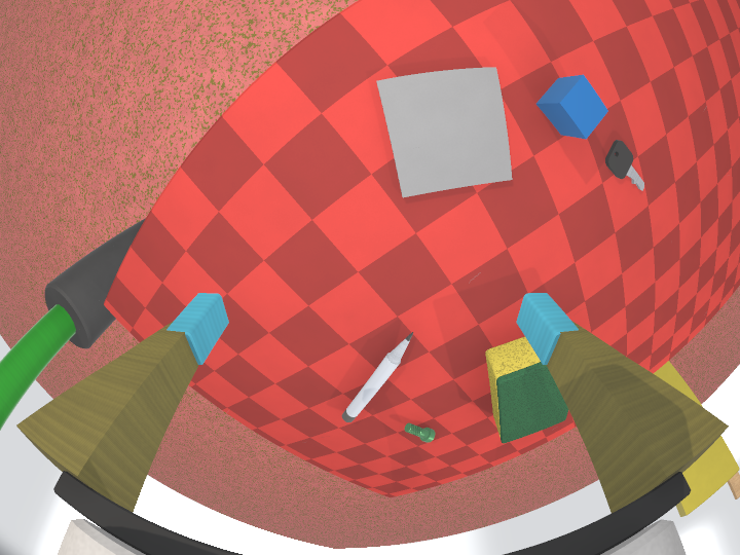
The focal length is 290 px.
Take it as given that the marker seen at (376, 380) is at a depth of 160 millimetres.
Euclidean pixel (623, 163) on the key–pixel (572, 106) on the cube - 56 millimetres.
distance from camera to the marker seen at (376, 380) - 160 millimetres.
